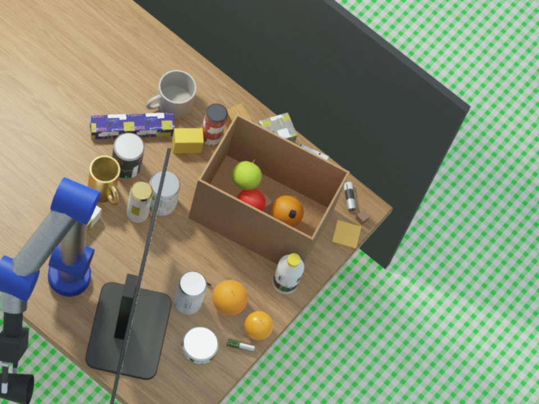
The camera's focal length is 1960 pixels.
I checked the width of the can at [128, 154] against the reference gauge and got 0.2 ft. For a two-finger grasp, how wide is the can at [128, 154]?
0.2 ft
